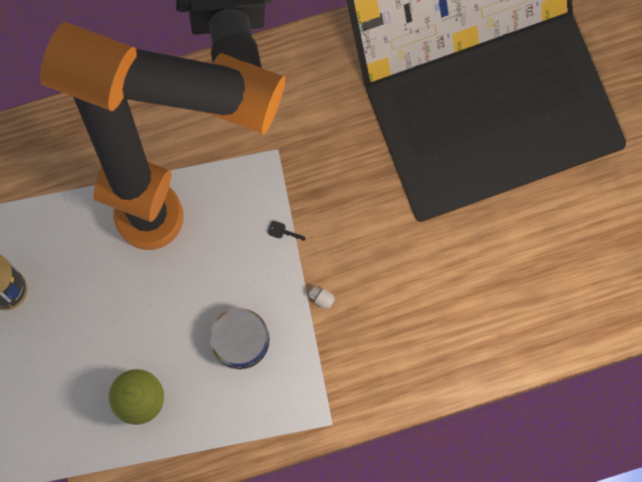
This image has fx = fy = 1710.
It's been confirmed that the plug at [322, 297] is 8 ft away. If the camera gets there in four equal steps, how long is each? It works out to 2 ft.
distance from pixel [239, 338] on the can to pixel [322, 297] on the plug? I get 0.4 ft.
